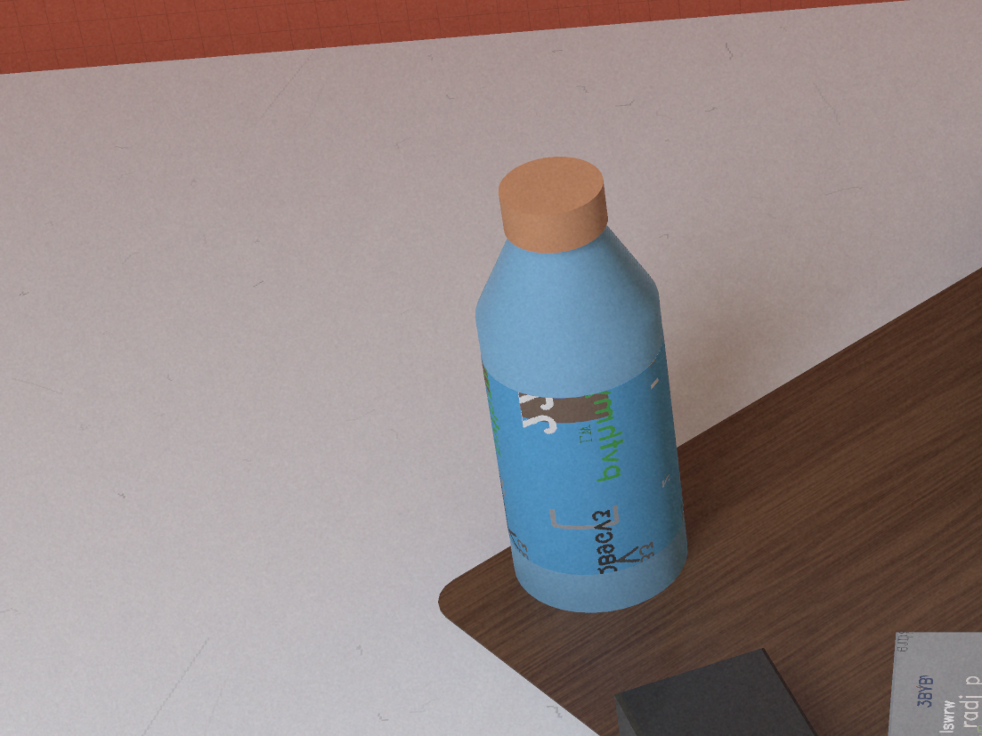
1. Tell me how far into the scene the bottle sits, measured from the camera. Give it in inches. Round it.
36 inches.
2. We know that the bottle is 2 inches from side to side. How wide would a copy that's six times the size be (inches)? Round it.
12 inches.
